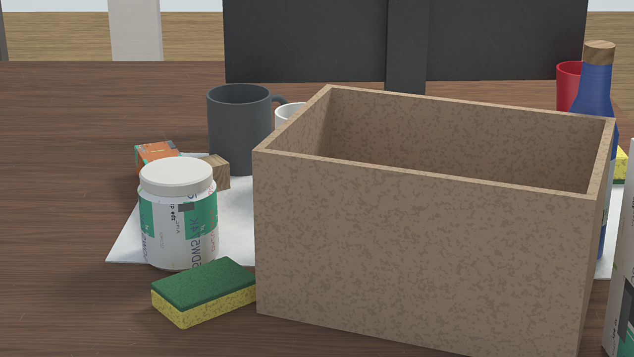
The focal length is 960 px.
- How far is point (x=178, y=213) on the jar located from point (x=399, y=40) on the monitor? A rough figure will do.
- Approx. 0.47 m
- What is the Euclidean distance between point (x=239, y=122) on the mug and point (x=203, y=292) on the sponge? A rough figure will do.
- Approx. 0.33 m
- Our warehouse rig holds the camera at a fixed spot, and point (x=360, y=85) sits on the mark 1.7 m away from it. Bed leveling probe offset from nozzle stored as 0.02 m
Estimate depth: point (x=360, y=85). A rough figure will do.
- 1.7 m
